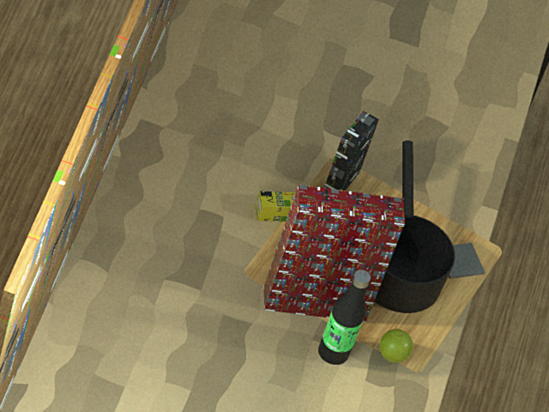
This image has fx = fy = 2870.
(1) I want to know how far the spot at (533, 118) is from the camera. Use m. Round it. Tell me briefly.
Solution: About 7.2 metres.
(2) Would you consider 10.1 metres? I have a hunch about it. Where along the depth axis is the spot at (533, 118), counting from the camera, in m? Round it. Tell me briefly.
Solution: Somewhere near 7.2 metres.
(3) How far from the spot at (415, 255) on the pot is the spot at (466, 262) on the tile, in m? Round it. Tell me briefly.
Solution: Around 0.1 metres.
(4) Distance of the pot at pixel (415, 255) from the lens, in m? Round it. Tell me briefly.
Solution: Approximately 5.6 metres.
